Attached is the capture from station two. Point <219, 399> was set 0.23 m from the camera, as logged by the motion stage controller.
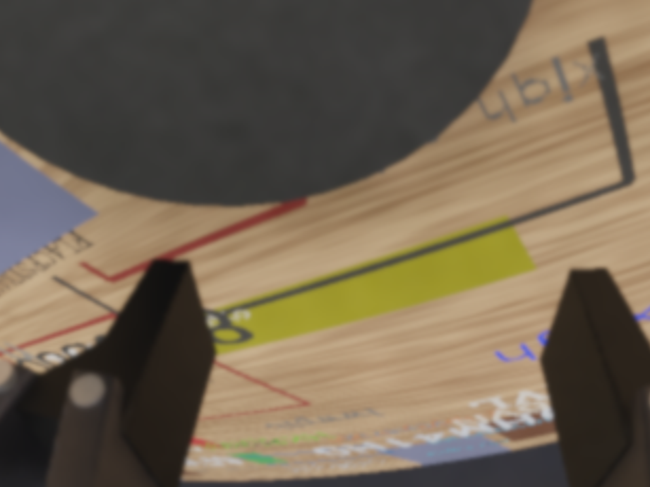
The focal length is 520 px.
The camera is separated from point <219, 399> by 0.23 m.
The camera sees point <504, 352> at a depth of 0.178 m.
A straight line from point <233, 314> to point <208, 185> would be 0.065 m long.
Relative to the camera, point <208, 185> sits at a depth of 0.098 m.
